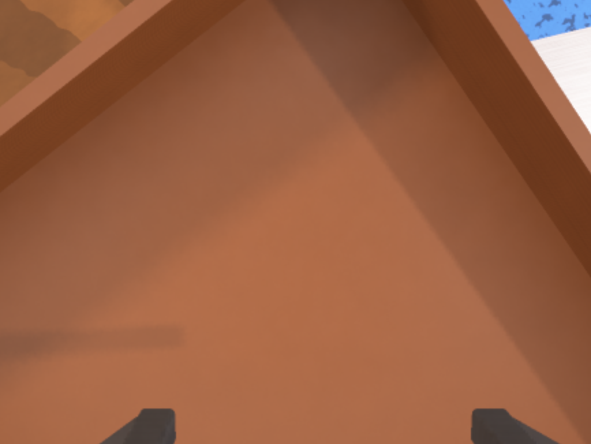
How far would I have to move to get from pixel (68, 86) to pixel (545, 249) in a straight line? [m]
0.164m
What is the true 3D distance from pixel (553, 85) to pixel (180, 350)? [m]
0.144m
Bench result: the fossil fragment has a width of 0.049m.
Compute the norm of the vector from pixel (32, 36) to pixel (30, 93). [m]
0.816m
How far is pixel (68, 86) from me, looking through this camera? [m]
0.128m
